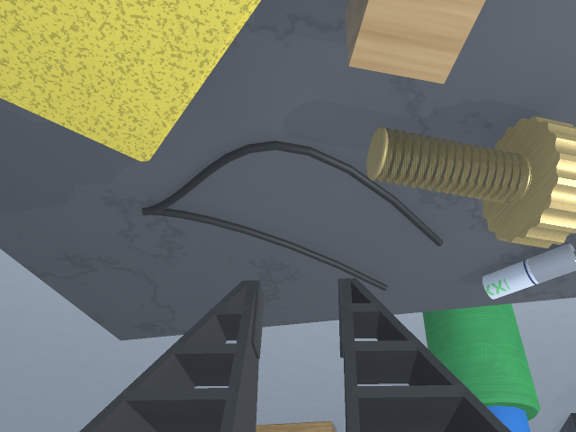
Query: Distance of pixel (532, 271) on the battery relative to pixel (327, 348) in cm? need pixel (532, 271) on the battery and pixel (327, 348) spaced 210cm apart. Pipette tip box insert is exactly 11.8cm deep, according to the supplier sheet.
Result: 185.9 centimeters
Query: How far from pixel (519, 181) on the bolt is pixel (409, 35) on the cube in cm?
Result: 7.3 centimeters
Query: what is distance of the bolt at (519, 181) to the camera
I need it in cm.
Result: 16.6 centimeters
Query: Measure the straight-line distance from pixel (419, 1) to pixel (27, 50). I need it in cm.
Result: 10.7 centimeters
